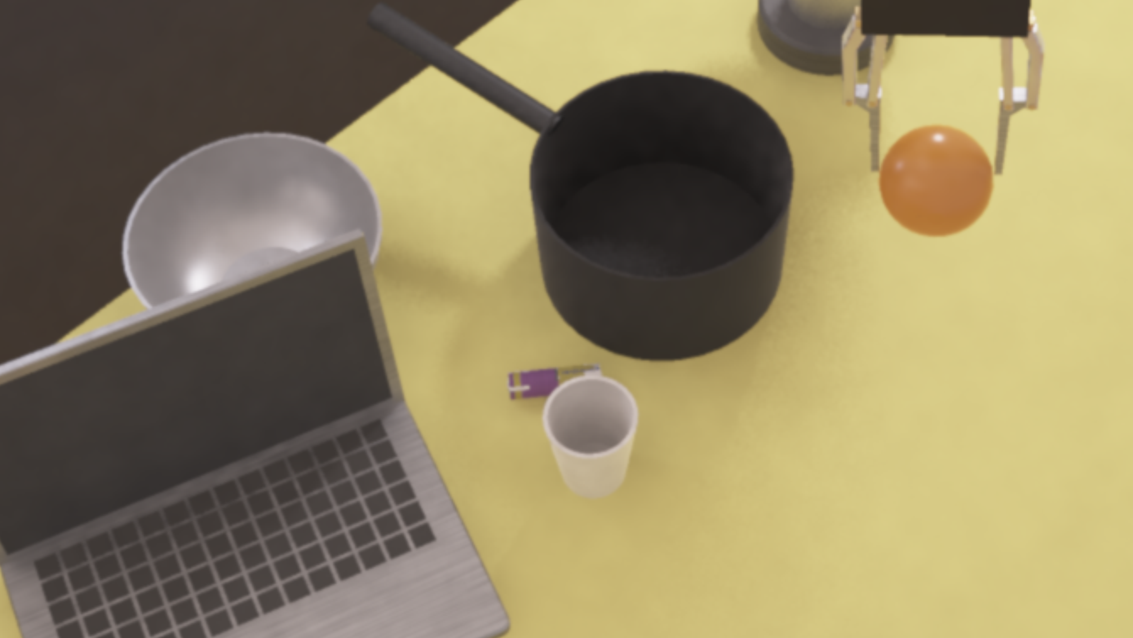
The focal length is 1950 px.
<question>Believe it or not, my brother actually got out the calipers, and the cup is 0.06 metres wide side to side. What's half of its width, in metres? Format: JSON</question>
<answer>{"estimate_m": 0.03}</answer>
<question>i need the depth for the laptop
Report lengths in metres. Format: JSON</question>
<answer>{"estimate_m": 1.37}</answer>
